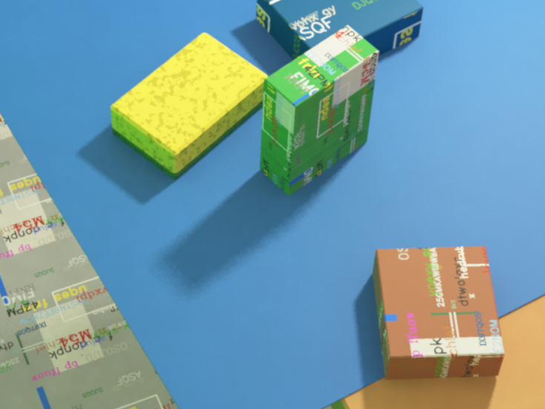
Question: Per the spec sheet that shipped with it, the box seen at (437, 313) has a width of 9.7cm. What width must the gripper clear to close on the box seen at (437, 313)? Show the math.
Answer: Actual span = 9.7 cm (your figure)
There's nothing to calculate: the width is 9.7 cm.
